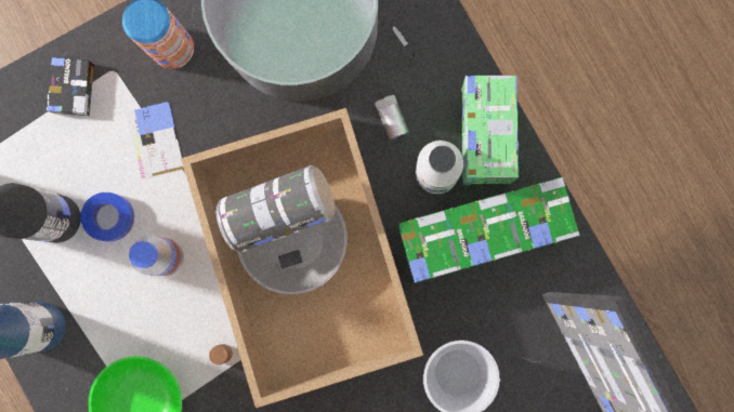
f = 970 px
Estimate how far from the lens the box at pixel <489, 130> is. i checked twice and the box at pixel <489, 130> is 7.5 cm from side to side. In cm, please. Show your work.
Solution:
Actual size ≈ 7.5 cm (your figure)
Edges: (462, 129), (516, 129)
Size in the image = 516 - 462 = 54 px
Distance = focal length × actual size / size in the image = 970 × 7.5 / 54 = 134.7 cm
